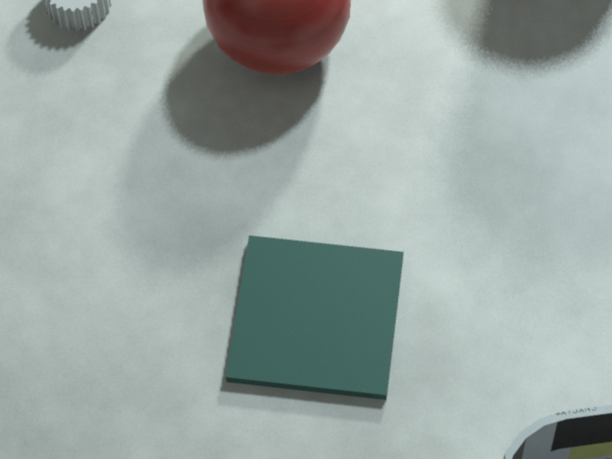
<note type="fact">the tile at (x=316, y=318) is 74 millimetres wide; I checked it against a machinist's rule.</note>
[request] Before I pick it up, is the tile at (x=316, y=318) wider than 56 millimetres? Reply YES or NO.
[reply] YES.
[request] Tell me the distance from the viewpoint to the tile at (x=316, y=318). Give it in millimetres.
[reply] 911 millimetres.
